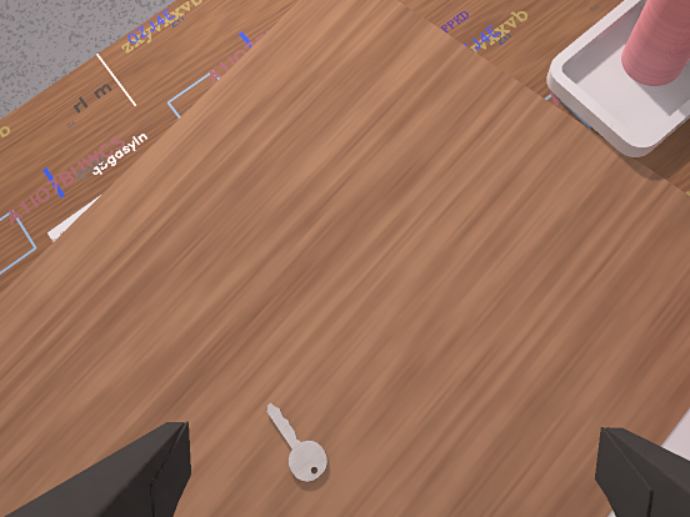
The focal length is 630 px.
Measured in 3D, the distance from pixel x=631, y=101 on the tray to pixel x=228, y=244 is 11.1 in.
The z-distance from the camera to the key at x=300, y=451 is 14.4 in.
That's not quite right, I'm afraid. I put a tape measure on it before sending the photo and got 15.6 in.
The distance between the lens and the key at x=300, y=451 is 15.6 in.
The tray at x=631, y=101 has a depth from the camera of 17.4 in.
